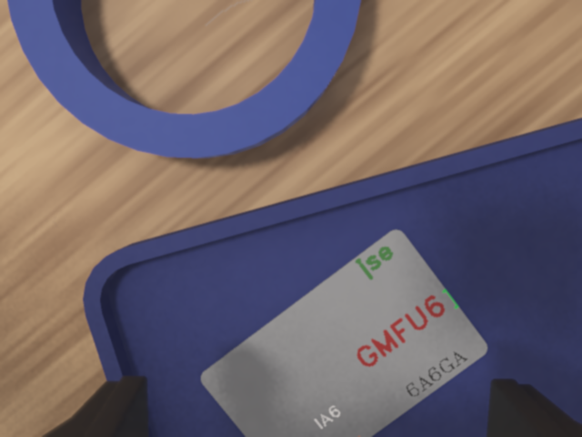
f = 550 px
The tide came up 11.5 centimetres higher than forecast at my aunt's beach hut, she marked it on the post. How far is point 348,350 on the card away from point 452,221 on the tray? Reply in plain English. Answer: The vector from point 348,350 on the card to point 452,221 on the tray has a length of 5.6 centimetres.
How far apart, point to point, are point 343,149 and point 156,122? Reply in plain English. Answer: Straight-line distance, point 343,149 to point 156,122: 6.2 centimetres.
